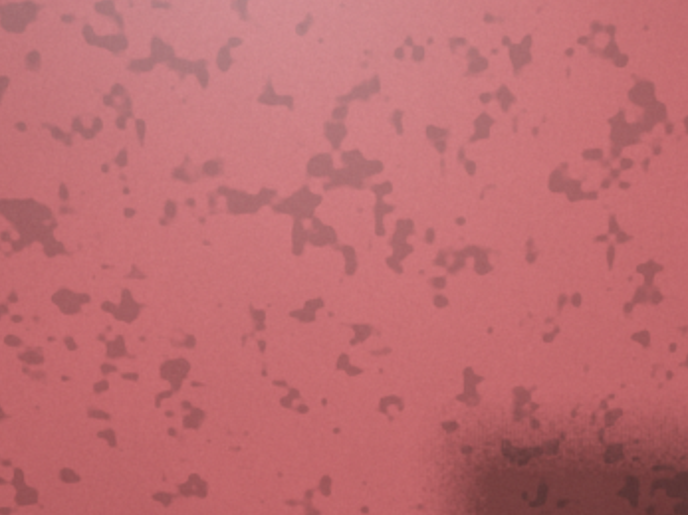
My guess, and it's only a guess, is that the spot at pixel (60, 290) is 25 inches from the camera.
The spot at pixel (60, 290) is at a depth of 4.3 inches.
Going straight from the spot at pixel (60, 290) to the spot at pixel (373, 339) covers 2.2 inches.
